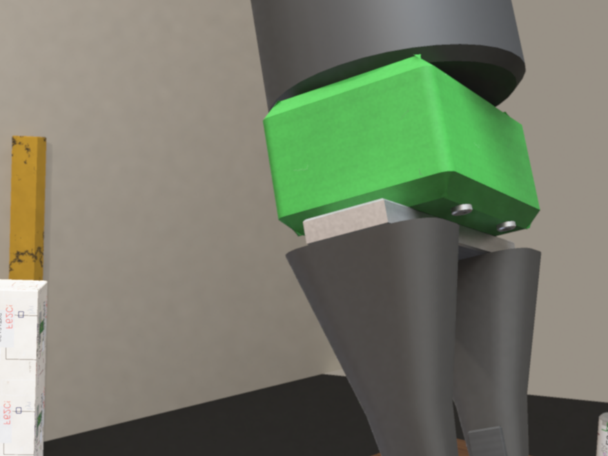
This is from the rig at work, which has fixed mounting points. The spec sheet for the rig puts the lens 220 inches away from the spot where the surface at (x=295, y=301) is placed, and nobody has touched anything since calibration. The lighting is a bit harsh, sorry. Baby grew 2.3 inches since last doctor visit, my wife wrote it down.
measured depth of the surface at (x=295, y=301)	220 inches
